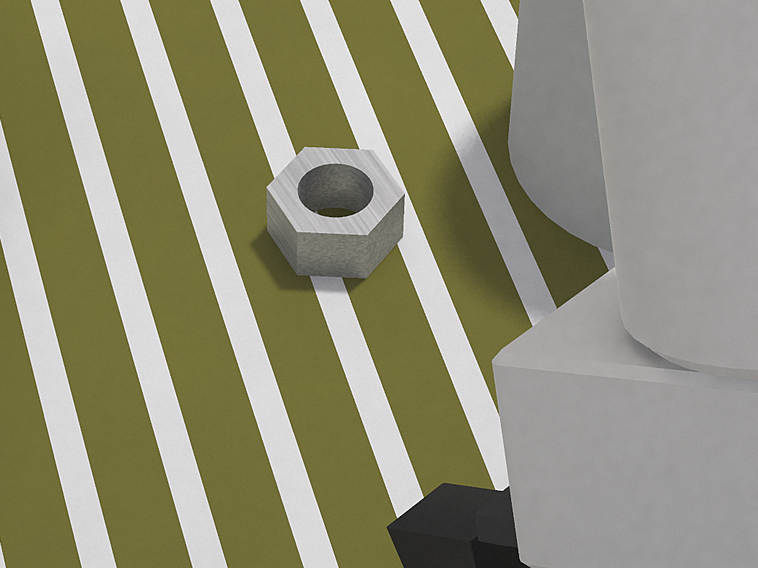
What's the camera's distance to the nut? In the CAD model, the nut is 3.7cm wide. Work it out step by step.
Physical size = 3.7 cm (from the question)
Edge pixels: (267, 209), (404, 215)
Apparent size = sqrt((404 - 267)^2 + (215 - 209)^2) = 137 px
Focal length: about 2460 px
Distance = focal length * physical size / apparent size = 2460 * 3.7 / 137 = 66.4 cm
